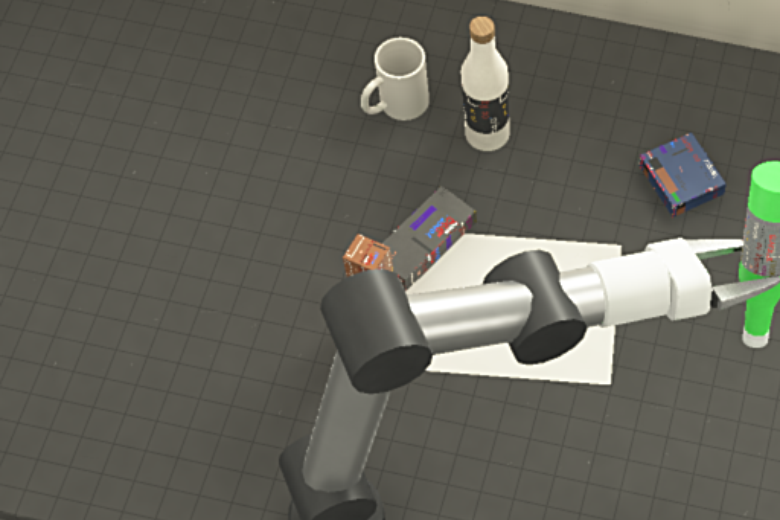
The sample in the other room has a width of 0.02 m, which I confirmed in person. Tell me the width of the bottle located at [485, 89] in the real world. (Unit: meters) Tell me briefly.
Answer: The bottle located at [485, 89] measures 0.06 m across.
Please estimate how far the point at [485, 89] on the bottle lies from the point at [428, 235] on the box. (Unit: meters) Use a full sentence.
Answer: The distance from the point at [485, 89] on the bottle to the point at [428, 235] on the box is 0.2 m.
